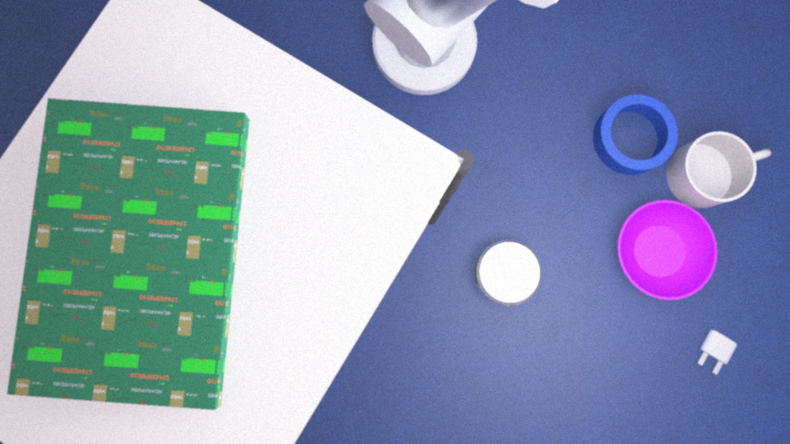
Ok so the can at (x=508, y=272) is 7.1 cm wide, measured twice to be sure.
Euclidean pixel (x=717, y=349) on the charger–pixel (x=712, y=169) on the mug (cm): 19.9
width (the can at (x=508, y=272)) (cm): 7.1
